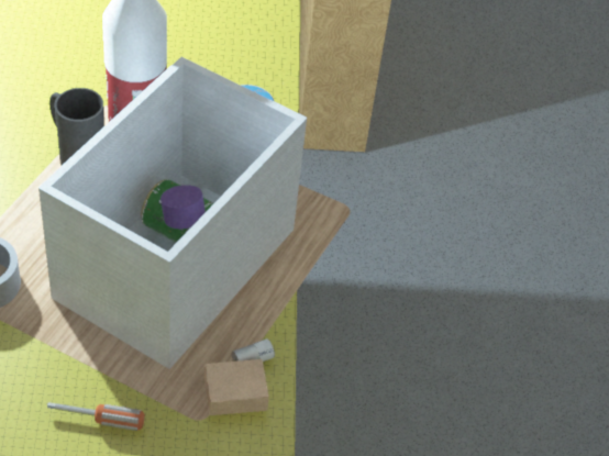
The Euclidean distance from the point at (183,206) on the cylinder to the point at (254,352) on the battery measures 0.21 meters.
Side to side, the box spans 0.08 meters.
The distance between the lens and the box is 1.63 meters.
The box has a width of 0.08 meters.
